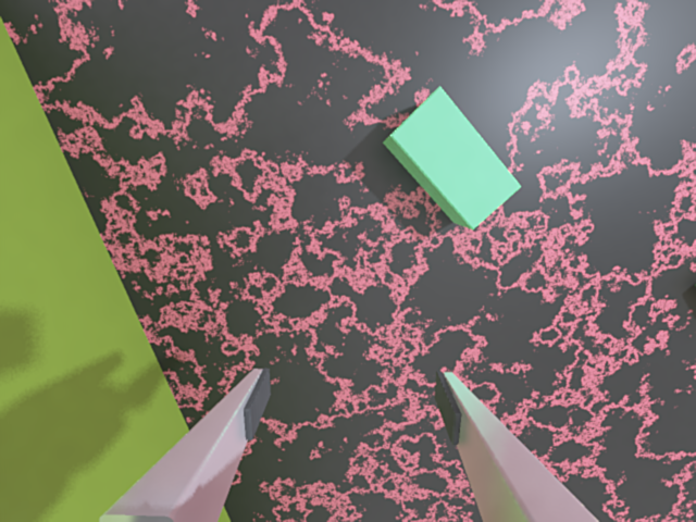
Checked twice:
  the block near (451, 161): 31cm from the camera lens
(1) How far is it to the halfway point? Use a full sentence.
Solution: It works out to 15.5cm.
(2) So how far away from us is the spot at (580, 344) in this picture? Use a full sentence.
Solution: The camera is separated from the spot at (580, 344) by 42.7cm.
